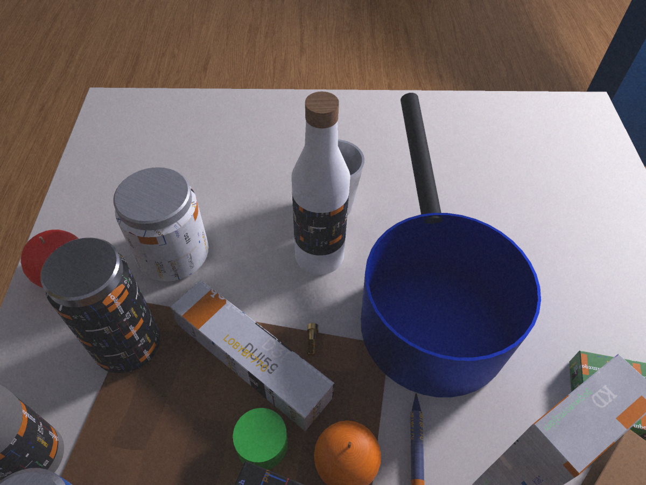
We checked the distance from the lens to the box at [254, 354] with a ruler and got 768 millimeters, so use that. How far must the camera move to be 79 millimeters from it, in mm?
That would be 689 millimeters.
